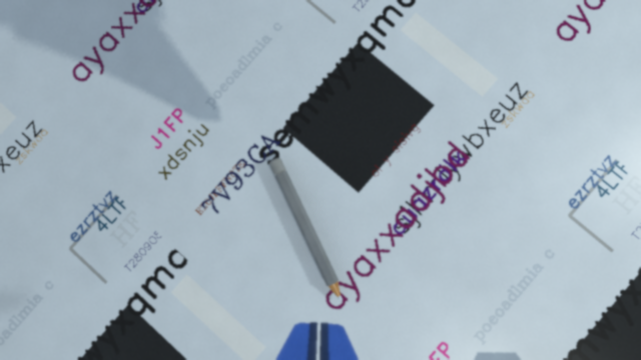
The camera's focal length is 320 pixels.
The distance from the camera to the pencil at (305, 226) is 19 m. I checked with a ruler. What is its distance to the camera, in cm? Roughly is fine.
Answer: 19 m can't be right. It looks like about 19 cm.
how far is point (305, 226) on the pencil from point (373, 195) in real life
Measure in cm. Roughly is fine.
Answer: 5 cm
